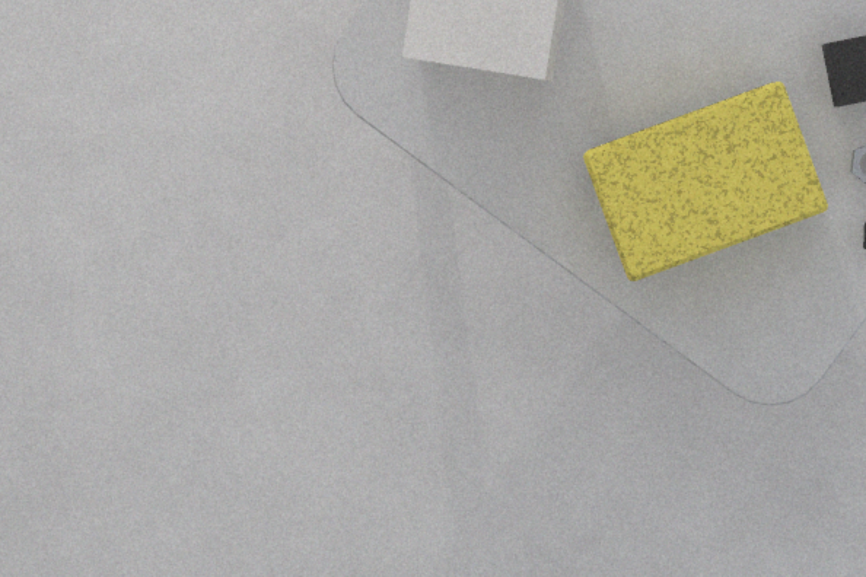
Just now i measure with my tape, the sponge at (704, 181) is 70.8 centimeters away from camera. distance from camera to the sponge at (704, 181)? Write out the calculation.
Depth = 70.8 cm (given)
Answer: 70.8 cm
